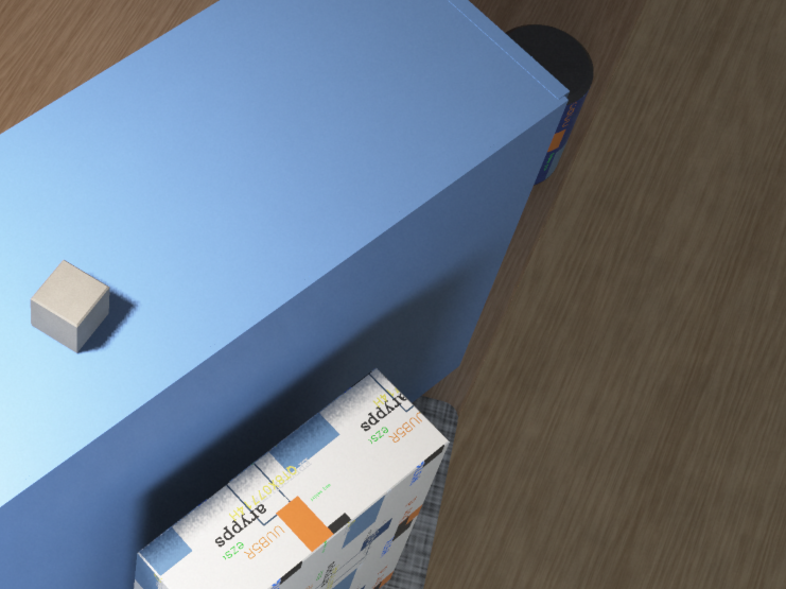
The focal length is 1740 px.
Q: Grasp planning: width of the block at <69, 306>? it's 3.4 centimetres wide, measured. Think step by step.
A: Physical span ≈ 3.4 cm (as stated)
There's nothing to calculate: the width is 3.4 cm.
